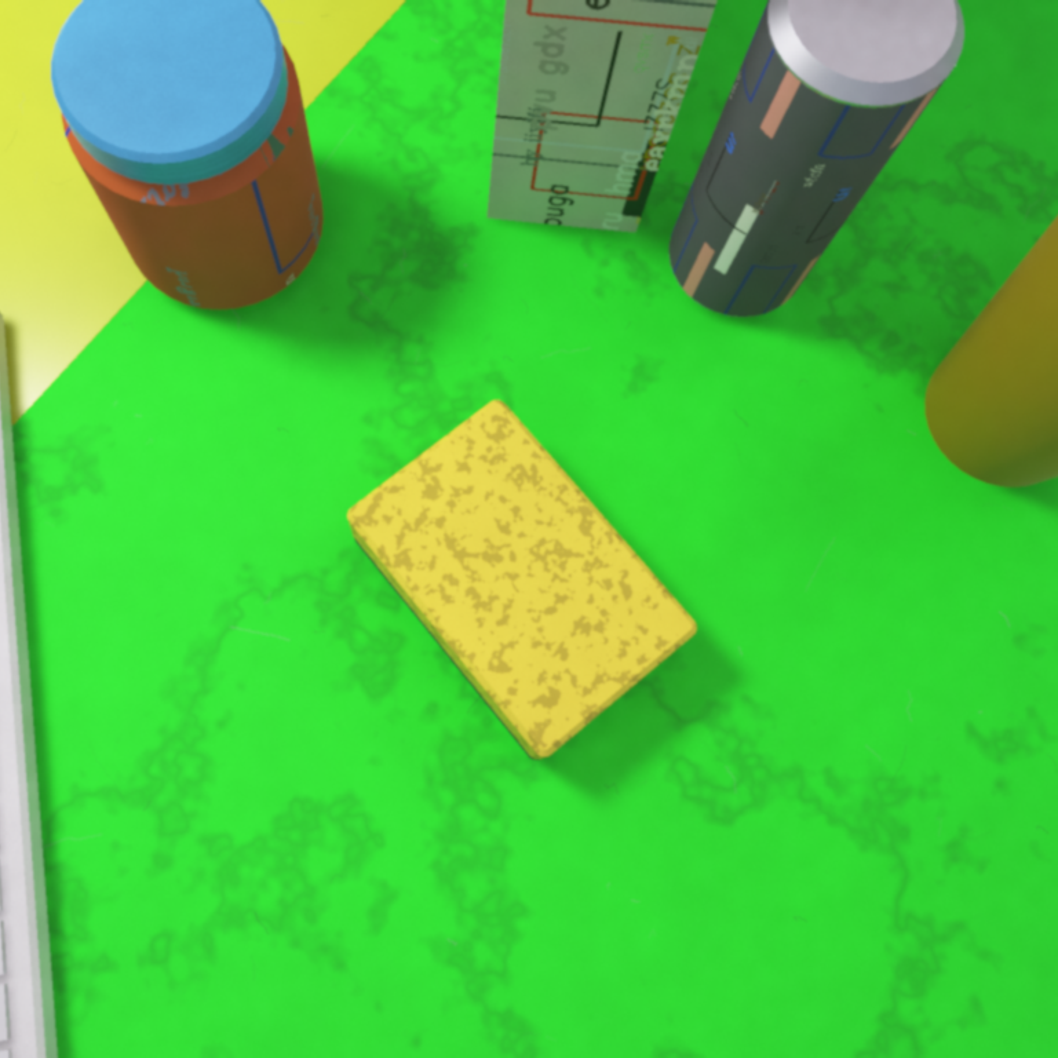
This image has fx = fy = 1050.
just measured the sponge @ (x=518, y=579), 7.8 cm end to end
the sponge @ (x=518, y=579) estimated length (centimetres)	7.8
